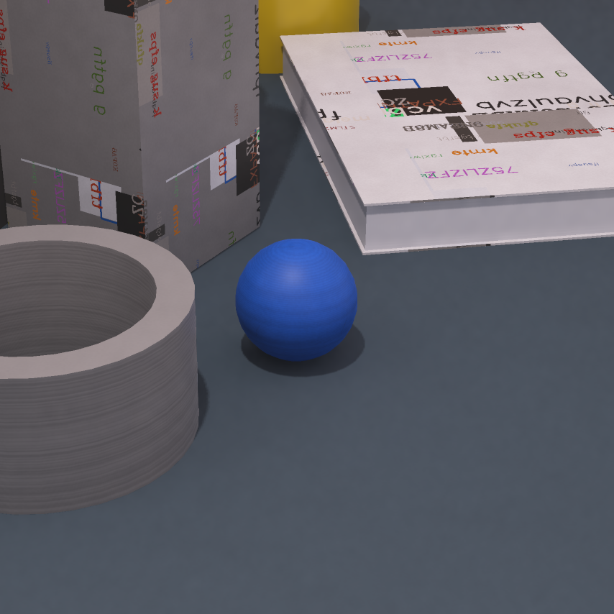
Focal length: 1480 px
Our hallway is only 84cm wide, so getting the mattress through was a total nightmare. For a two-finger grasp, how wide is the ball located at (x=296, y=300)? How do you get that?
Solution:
Depth ~ 50.7 cm
Edges: (236, 300), (356, 300)
Size in pixels = 356 - 236 = 120 px
Physical size = depth * size in pixels / focal length = 50.7 * 120 / 1480 = 4.1 cm
